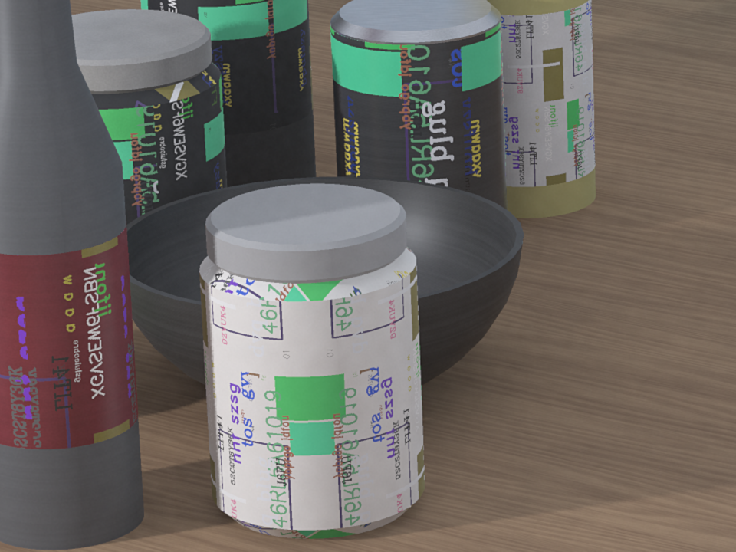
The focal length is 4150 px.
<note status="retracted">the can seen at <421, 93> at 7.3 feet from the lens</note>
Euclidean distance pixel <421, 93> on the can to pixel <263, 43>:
0.4 feet
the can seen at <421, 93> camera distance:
5.8 feet
